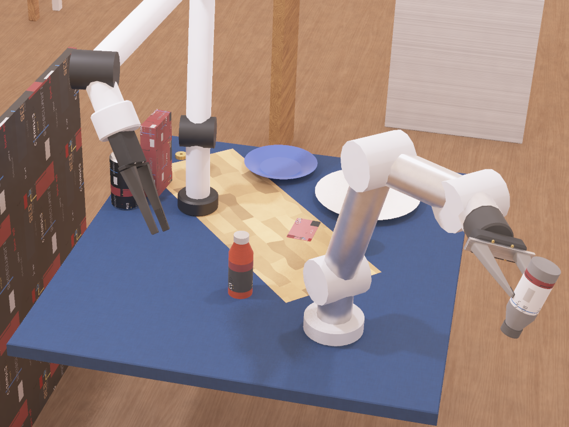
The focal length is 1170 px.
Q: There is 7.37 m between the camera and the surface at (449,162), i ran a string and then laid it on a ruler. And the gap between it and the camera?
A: 7.37 m
